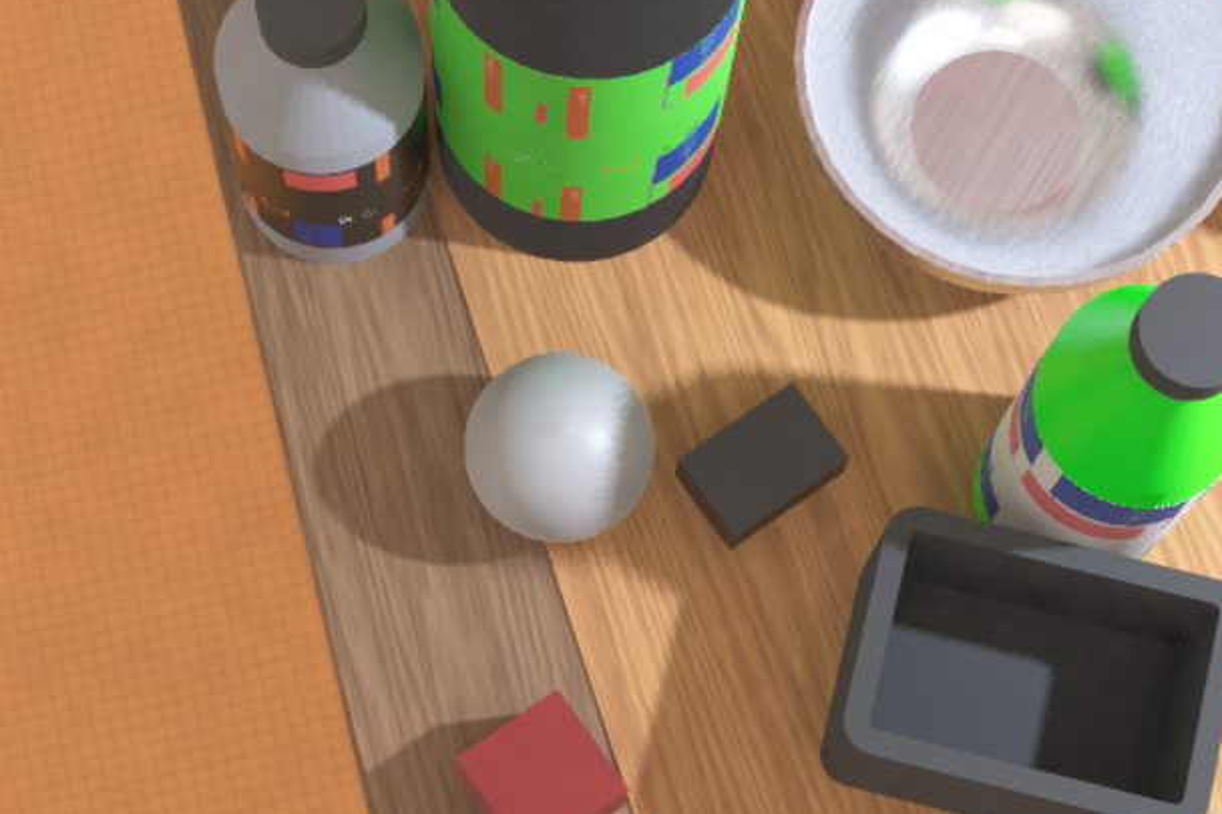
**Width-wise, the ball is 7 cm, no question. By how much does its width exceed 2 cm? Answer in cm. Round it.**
It works out to 5 cm.

